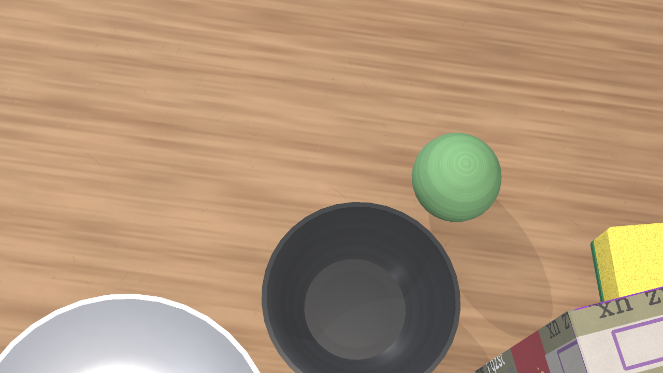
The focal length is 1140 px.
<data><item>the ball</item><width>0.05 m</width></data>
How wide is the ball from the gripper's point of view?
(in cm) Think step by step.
Real size: about 5.0 cm (as stated)
There's nothing to calculate: the width is 5.0 cm.
